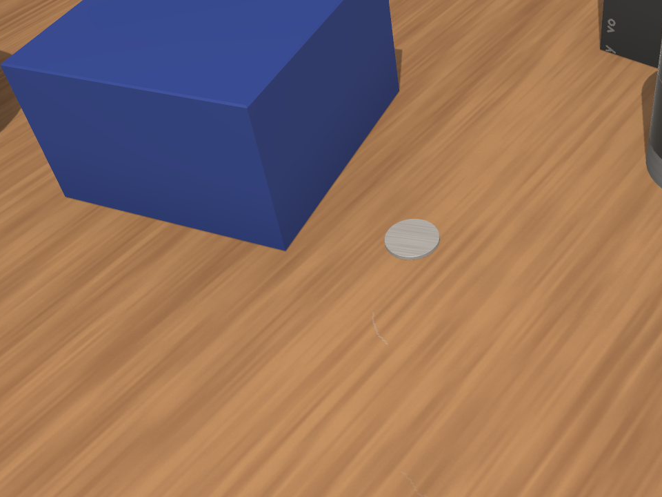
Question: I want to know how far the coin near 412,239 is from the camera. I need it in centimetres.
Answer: 36.7 centimeters.

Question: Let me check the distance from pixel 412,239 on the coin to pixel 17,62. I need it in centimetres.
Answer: 19 centimeters.

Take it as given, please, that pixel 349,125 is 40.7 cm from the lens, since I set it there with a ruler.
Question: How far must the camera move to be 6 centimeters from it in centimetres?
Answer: 34.7 centimeters.

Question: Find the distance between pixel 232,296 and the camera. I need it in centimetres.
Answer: 36.2 centimeters.

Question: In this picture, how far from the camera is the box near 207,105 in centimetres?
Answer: 33.3 centimeters.

